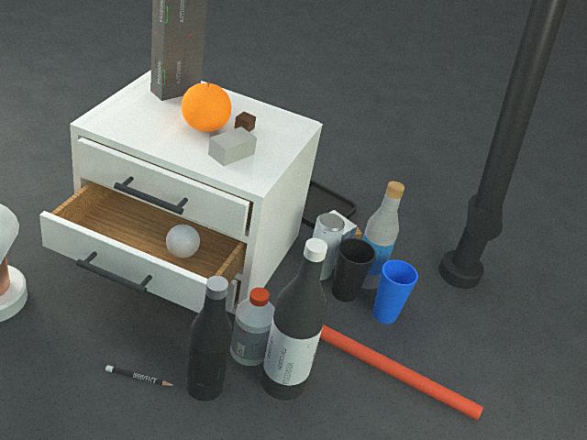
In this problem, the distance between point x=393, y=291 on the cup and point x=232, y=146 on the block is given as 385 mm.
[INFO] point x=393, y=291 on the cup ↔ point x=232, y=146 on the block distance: 385 mm
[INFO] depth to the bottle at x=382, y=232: 1177 mm
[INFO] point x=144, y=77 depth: 1213 mm
